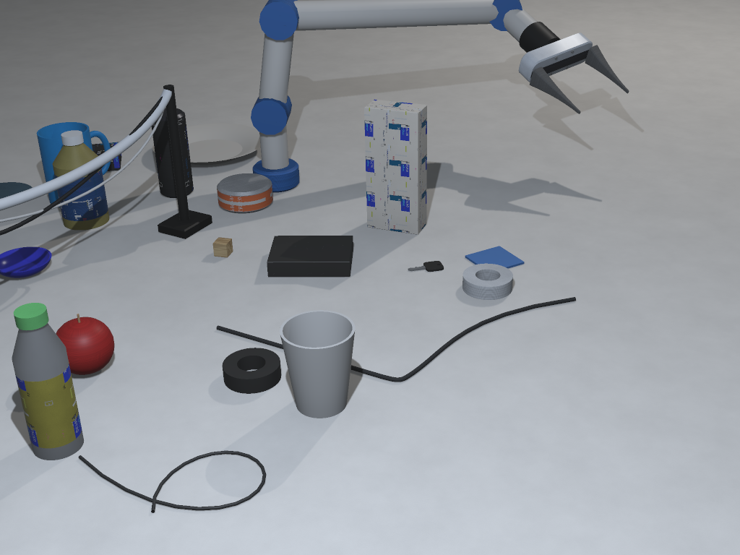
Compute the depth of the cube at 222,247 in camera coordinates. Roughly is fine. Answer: Approximately 1.37 m.
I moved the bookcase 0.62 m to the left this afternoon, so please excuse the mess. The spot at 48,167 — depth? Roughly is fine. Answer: Approximately 1.52 m.
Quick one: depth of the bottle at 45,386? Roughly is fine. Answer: Approximately 0.95 m.
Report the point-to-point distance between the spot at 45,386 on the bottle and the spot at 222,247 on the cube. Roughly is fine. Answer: Approximately 0.46 m.
